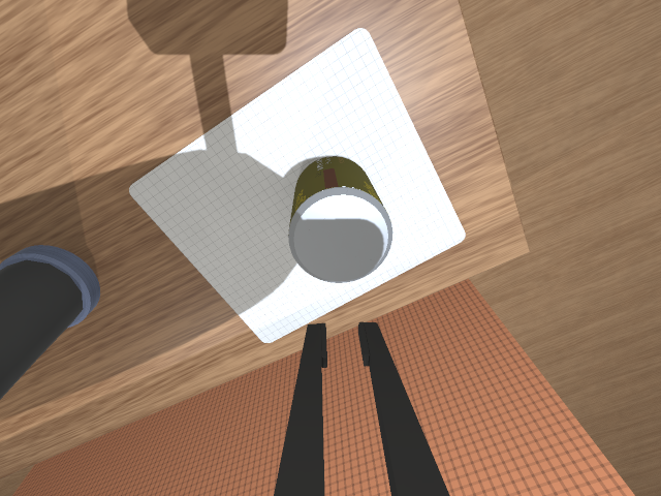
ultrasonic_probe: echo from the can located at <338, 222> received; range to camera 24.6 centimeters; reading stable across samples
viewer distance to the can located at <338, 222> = 24.6 centimeters
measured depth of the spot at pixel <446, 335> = 82.5 centimeters
